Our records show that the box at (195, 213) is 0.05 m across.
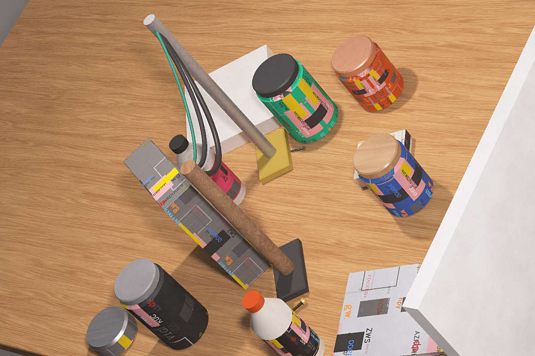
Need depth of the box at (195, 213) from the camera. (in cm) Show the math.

Actual size ≈ 5.0 cm (from the question)
Endpoints: (181, 227), (209, 202)
Size in the image = sqrt((209 - 181)^2 + (227 - 202)^2) = 38 px
Focal length ≈ 1530 px
Depth = focal length * actual size / size in the image = 1530 * 5.0 / 38 = 201.3 cm
